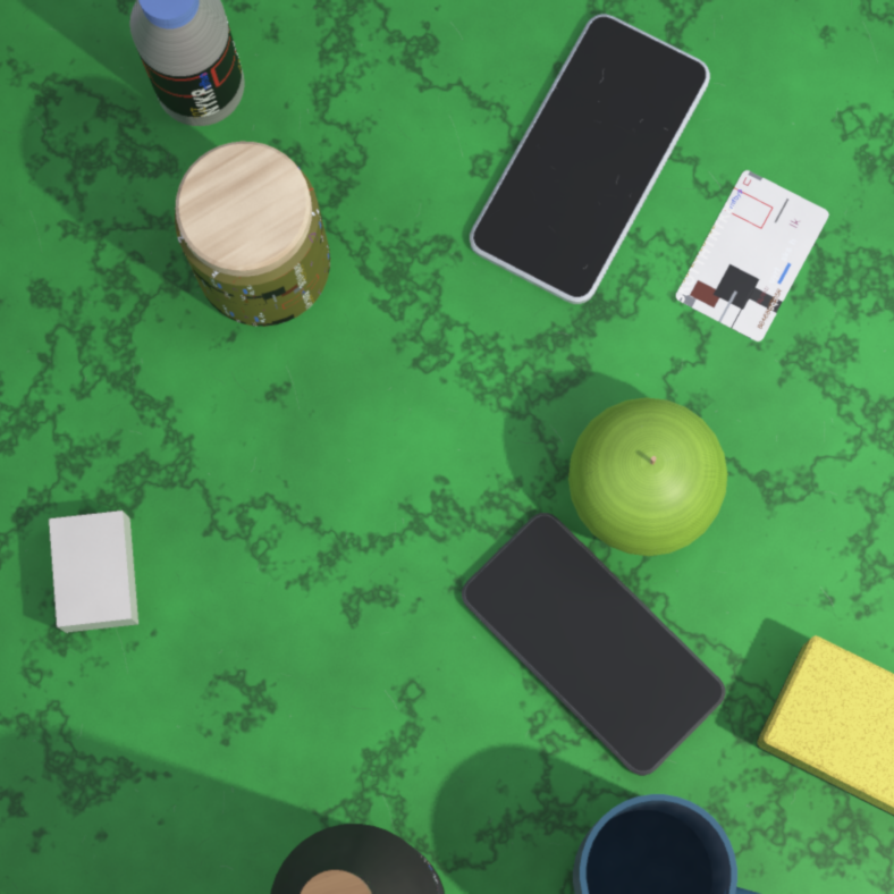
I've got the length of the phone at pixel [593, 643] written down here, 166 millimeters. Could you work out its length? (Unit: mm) 166
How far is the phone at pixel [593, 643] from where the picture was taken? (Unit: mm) 1427
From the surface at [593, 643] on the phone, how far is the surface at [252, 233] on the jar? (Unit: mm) 333
